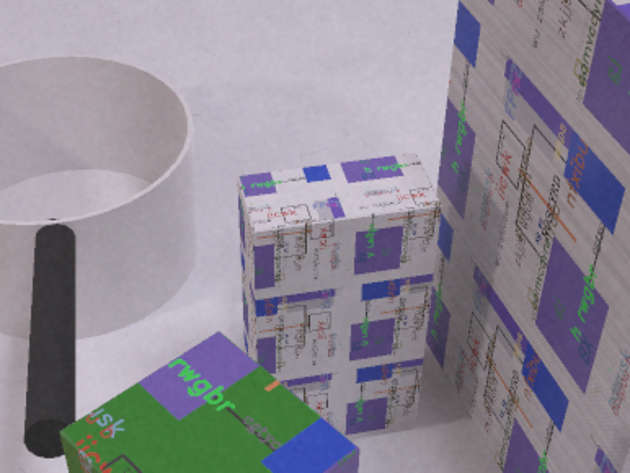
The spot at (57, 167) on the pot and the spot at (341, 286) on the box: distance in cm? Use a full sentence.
The 3D distance between the spot at (57, 167) on the pot and the spot at (341, 286) on the box comes to 32 centimetres.

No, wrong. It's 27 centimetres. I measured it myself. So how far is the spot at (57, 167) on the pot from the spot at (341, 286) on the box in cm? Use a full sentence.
In the real scene, the spot at (57, 167) on the pot and the spot at (341, 286) on the box are separated by 27 centimetres, point to point.

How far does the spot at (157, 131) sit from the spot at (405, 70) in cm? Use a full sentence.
The segment joining the spot at (405, 70) and the spot at (157, 131) has a length of 20 centimetres.

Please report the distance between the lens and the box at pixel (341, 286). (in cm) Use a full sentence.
Relative to the camera, the box at pixel (341, 286) sits at a depth of 45 centimetres.

